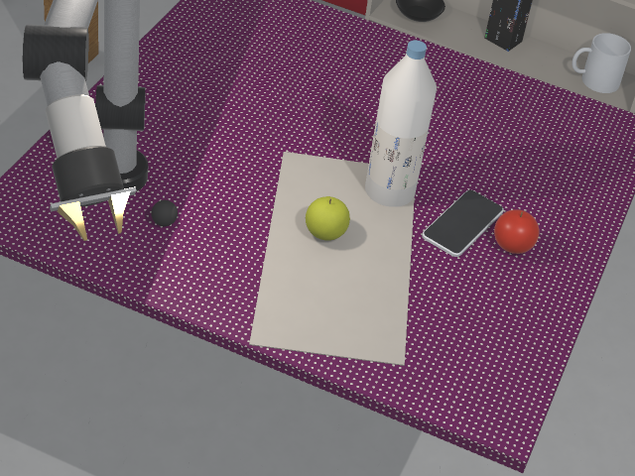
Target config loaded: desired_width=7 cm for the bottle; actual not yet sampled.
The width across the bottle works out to 8 cm.
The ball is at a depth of 214 cm.
